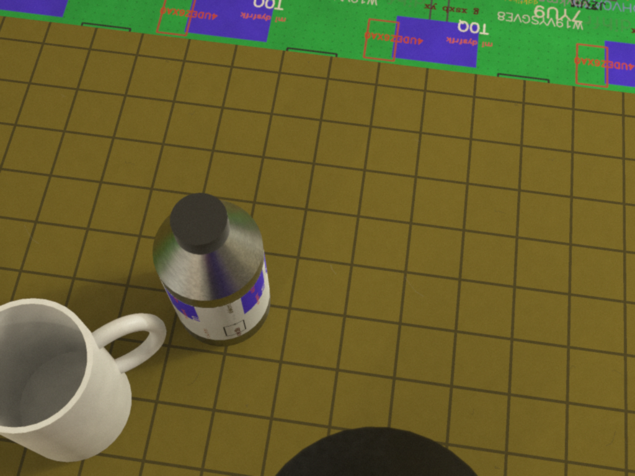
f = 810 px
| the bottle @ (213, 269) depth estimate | 43.5 centimetres. |
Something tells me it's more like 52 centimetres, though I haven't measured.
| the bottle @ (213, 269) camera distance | 43.5 centimetres. |
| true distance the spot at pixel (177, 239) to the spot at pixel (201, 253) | 1.5 centimetres. |
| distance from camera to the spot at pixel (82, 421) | 43.9 centimetres. |
